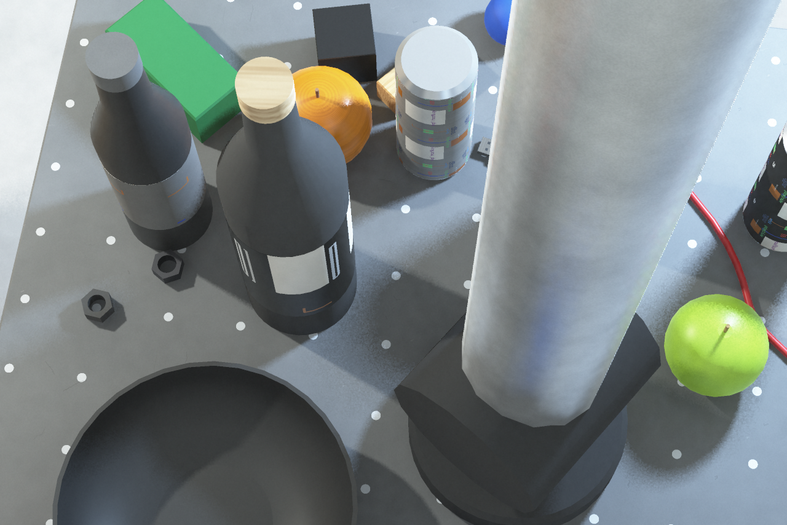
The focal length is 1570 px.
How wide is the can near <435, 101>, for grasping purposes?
I'd say 0.052m.

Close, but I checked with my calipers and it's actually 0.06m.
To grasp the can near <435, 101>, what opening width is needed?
0.06m, as you mentioned.

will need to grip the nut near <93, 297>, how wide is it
0.025m

